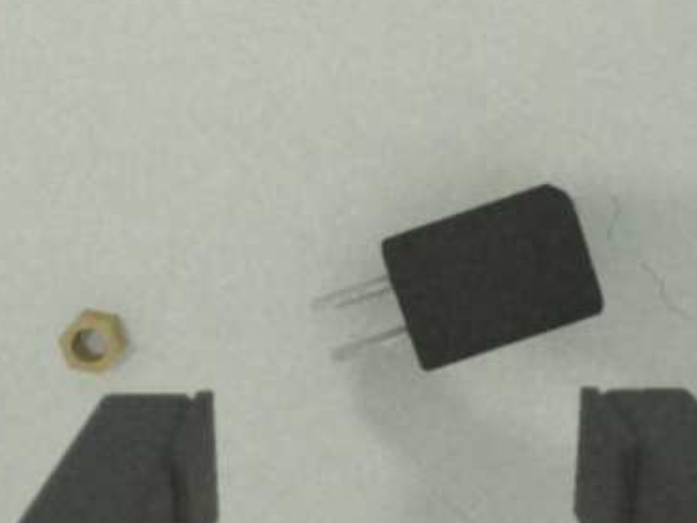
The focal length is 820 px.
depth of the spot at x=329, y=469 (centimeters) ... 20.5
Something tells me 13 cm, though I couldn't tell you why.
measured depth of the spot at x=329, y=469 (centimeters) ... 20.5
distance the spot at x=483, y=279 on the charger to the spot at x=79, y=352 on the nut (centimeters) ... 9.6
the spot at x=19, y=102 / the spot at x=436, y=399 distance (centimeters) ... 12
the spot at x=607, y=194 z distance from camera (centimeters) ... 19.1
